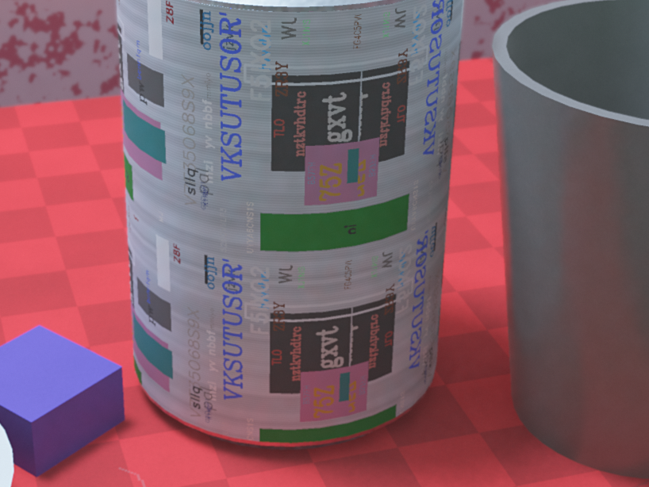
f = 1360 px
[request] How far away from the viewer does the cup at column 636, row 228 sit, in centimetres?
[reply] 26.6 centimeters
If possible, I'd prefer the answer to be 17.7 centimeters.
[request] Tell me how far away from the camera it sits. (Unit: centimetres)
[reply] 26.6 centimeters
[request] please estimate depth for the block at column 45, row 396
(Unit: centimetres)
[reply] 29.8 centimeters
